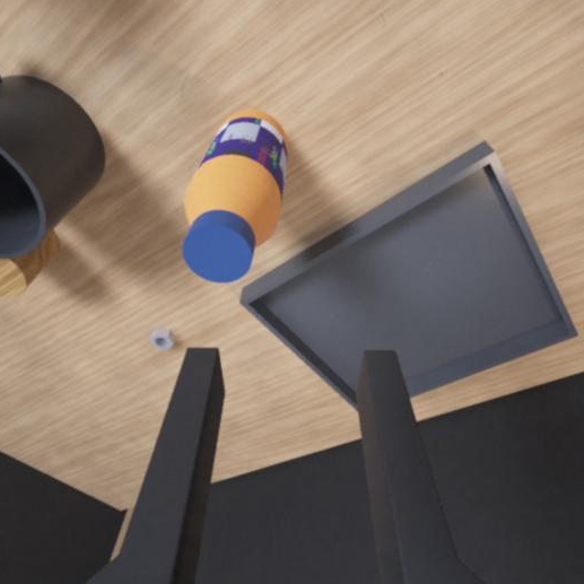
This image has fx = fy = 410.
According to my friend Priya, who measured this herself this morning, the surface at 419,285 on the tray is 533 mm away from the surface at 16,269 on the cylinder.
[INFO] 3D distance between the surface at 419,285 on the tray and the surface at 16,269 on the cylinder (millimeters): 533
